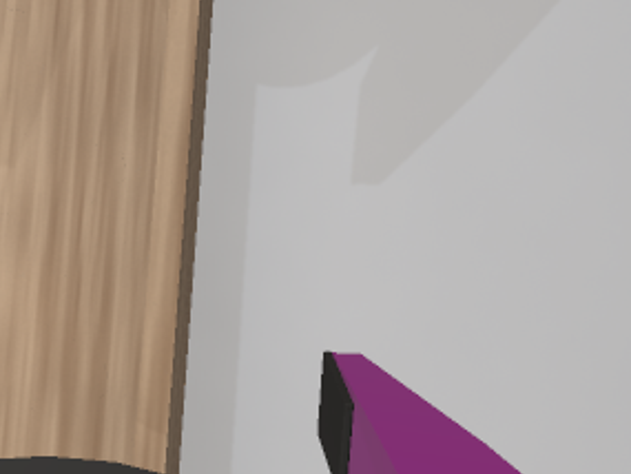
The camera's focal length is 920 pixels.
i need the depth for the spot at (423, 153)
0.248 metres
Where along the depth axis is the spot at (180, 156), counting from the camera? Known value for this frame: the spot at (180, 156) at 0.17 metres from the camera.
0.17 metres
